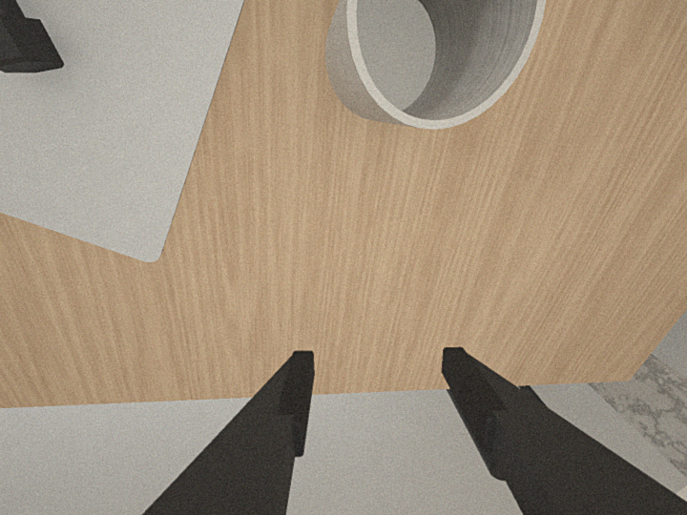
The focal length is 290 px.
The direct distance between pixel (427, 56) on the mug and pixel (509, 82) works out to 0.08 meters.
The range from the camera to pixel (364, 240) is 0.215 meters.
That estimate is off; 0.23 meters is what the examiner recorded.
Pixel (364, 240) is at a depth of 0.23 meters.
